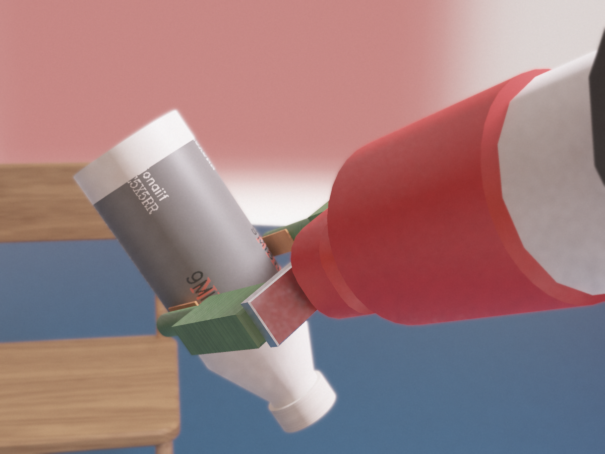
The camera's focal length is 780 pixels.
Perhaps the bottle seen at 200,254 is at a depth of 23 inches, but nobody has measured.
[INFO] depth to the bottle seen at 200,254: 13.1 inches
